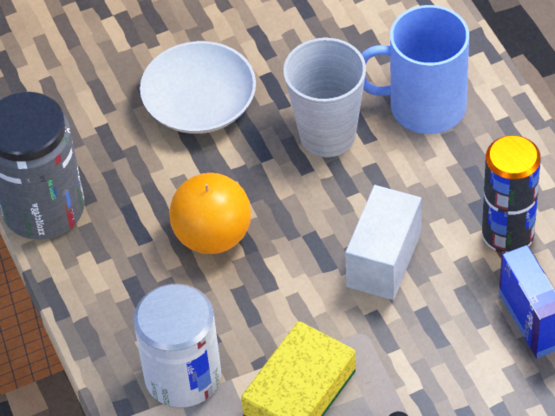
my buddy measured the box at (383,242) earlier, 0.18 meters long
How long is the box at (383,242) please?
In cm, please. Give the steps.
Real span = 18.0 cm, as given
Answer: 18.0 cm
